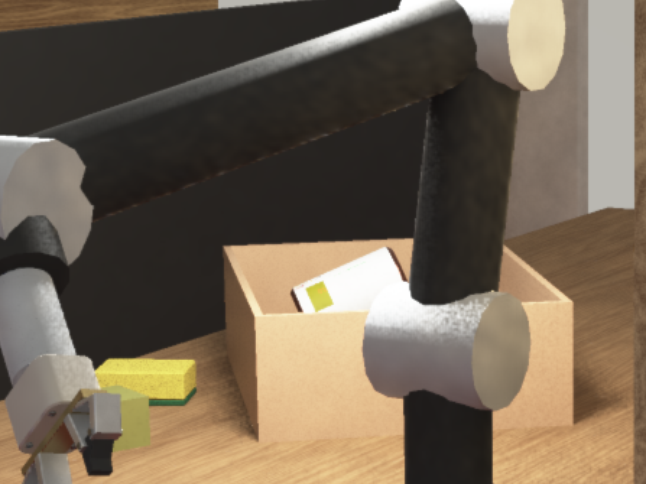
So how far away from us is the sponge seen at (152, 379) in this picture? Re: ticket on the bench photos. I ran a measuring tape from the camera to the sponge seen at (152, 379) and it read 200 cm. 200 cm
